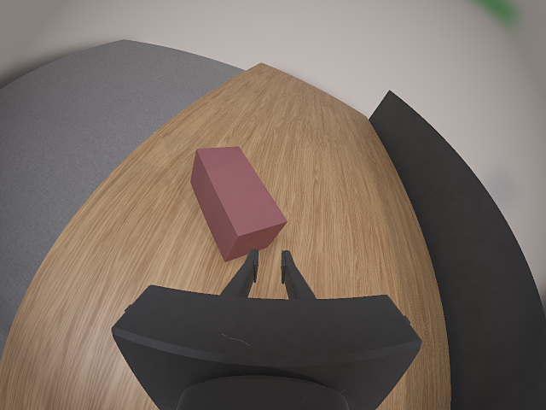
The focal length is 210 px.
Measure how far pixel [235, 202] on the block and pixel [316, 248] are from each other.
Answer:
0.147 m
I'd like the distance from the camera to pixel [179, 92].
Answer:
2.295 m
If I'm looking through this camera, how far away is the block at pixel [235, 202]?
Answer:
0.214 m
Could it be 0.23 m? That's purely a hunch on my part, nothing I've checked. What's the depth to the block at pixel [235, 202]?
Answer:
0.214 m
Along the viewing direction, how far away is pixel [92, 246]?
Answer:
0.169 m
